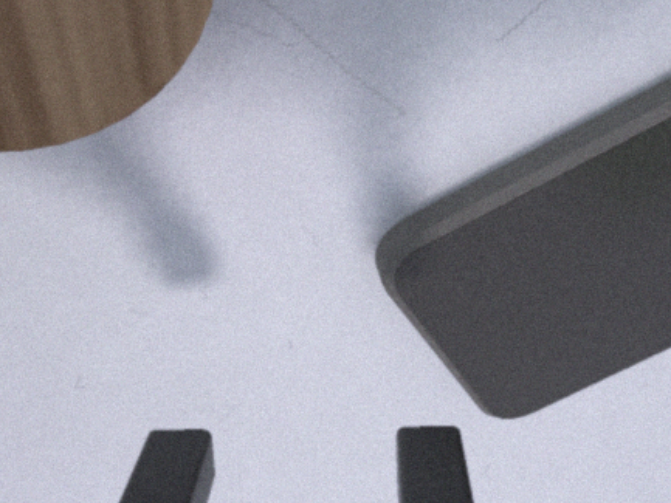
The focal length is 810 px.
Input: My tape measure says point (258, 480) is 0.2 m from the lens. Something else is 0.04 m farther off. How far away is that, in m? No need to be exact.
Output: 0.24
